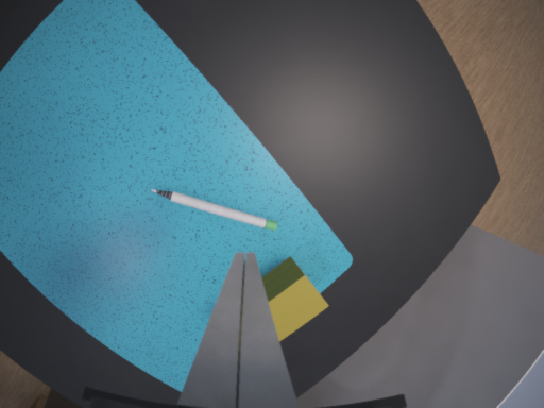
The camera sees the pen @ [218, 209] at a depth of 10.1 inches.
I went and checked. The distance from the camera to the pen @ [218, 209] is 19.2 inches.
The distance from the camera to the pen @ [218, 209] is 19.2 inches.
